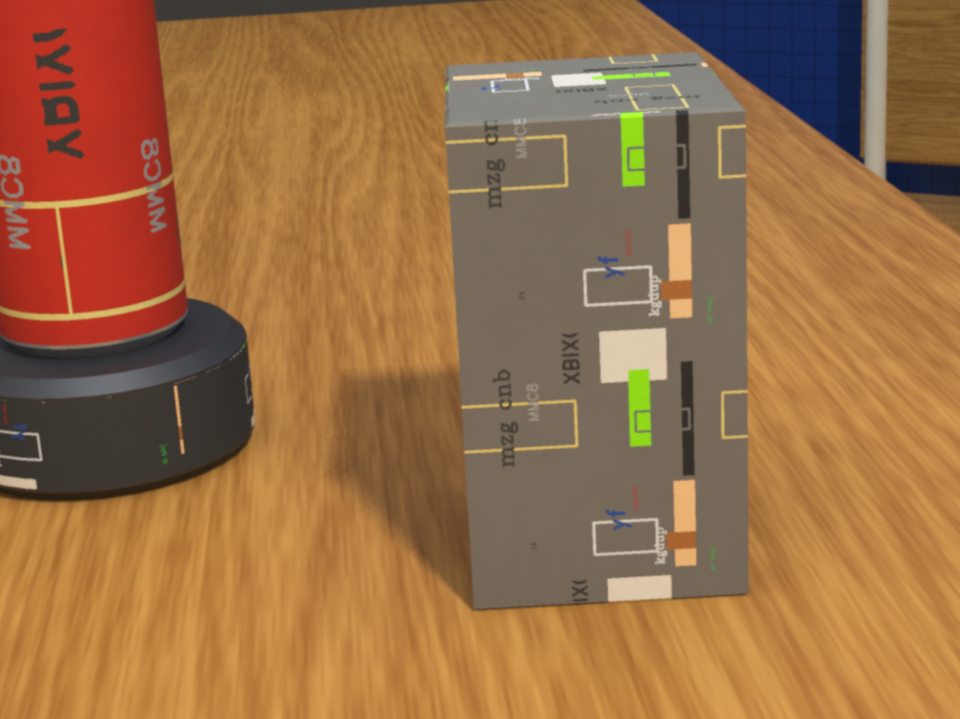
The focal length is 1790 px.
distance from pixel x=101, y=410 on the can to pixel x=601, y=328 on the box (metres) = 0.154
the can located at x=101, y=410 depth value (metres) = 0.475
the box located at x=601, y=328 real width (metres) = 0.063
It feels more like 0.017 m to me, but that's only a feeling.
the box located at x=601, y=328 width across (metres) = 0.063
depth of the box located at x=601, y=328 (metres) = 0.391
